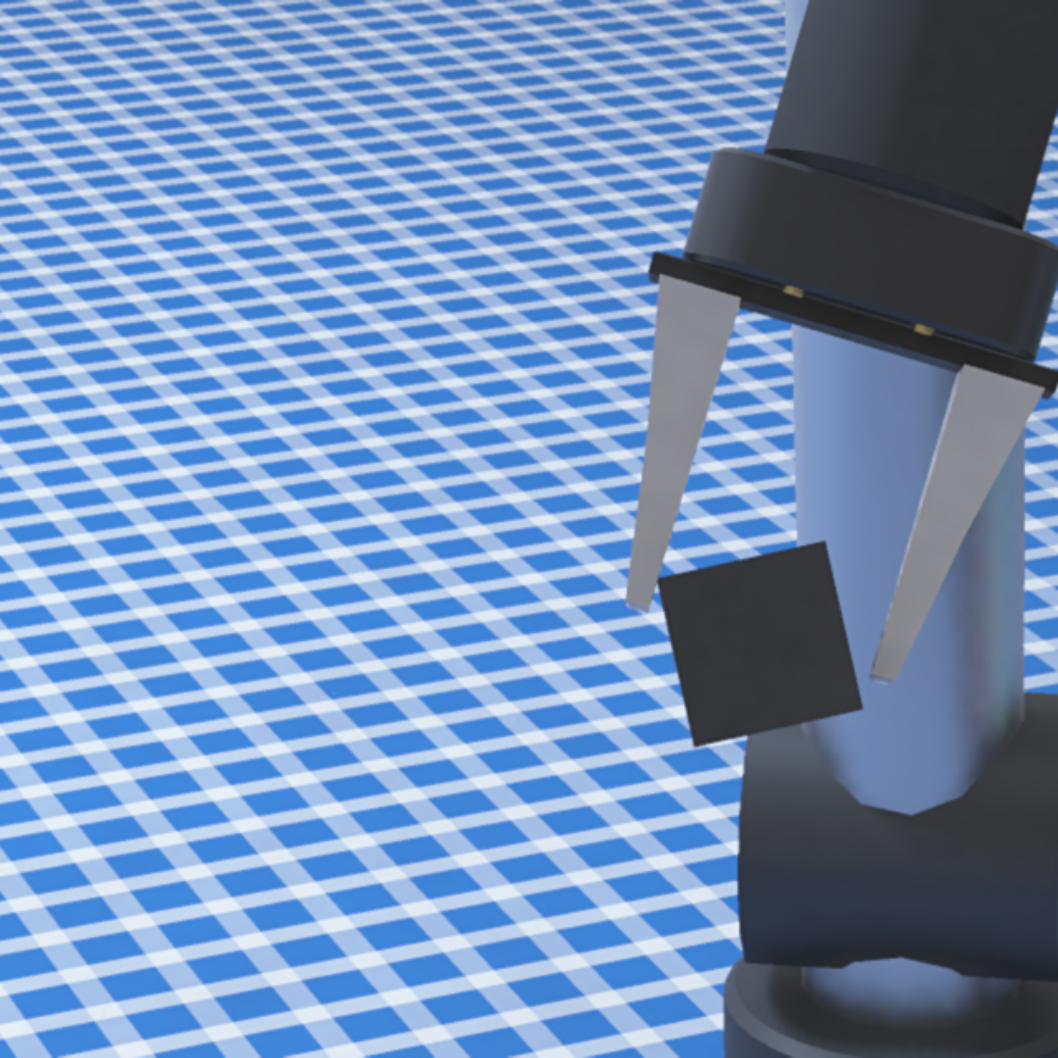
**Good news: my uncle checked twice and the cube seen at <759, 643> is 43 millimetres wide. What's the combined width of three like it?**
It works out to 129 millimetres.

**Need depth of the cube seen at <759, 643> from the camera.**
It's 1157 millimetres away.

